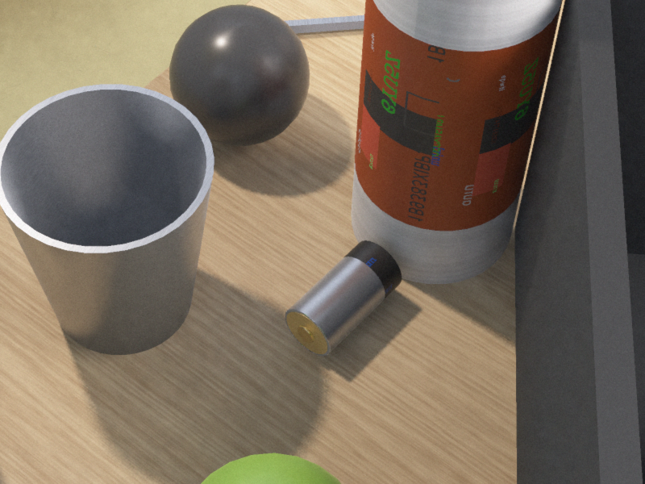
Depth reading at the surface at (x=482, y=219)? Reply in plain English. 0.623 m, roughly.
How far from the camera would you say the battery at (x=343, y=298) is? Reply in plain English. About 0.619 m from the camera.
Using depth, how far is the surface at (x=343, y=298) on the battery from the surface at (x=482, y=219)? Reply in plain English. I get 0.069 m.
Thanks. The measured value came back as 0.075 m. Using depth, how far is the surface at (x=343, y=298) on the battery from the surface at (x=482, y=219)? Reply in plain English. 0.075 m
